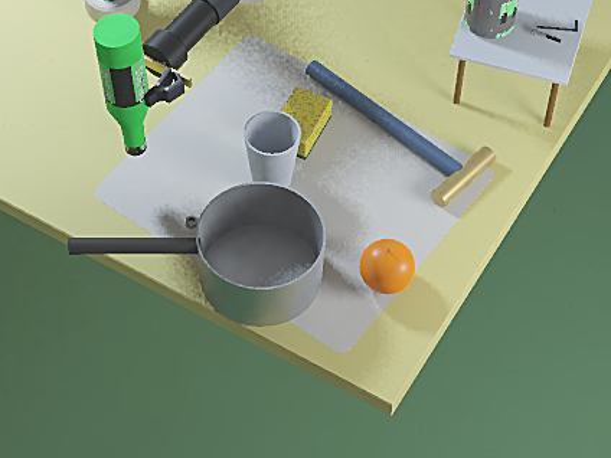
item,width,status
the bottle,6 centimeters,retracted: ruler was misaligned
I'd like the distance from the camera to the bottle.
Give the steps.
Real span ~ 5.8 cm
Endpoints: (103, 88), (147, 81)
Span in pixels = sqrt((147 - 103)**2 + (88 - 81)**2) = 45 px
Focal length ~ 1750 px
Depth = focal length * real span / span in pixels = 1750 * 5.8 / 45 = 225.6 cm
